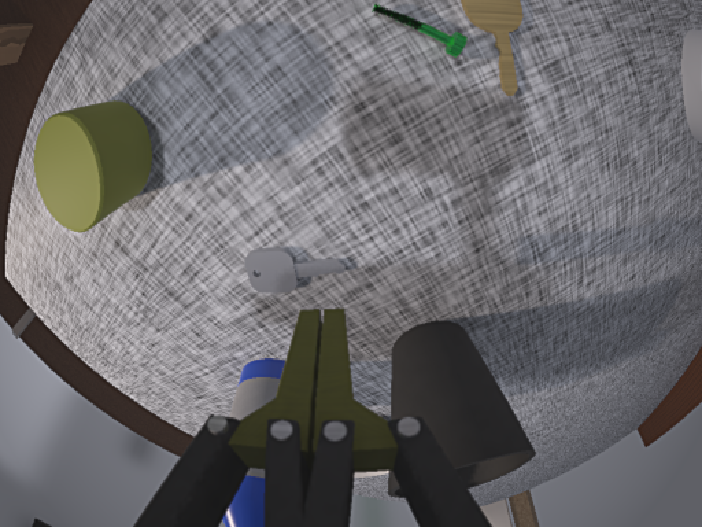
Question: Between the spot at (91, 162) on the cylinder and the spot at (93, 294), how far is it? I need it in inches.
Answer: 5.1

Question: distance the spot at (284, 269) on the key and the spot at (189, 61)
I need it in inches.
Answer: 4

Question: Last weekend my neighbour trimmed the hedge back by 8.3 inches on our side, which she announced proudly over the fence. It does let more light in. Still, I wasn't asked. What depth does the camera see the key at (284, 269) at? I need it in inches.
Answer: 5

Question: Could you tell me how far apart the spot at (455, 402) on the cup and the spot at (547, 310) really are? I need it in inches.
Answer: 4.1

